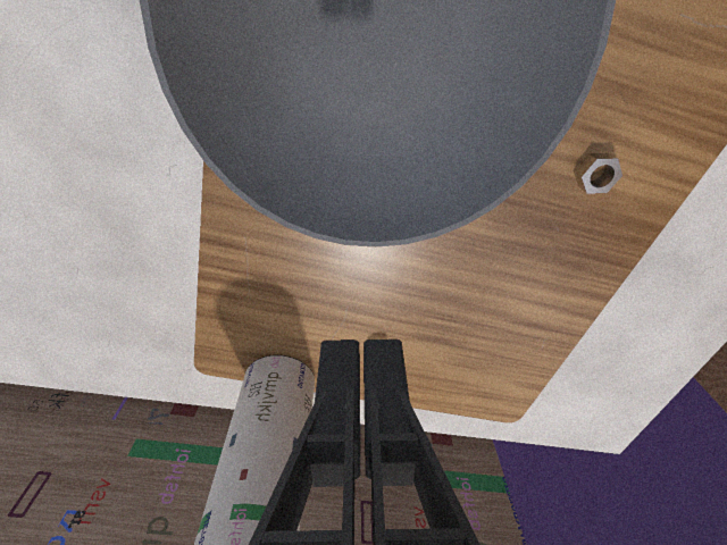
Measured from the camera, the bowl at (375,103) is 20 centimetres away.
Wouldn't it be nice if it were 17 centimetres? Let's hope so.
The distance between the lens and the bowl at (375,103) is 20 centimetres.
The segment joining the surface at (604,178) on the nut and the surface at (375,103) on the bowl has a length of 13 centimetres.
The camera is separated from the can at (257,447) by 23 centimetres.
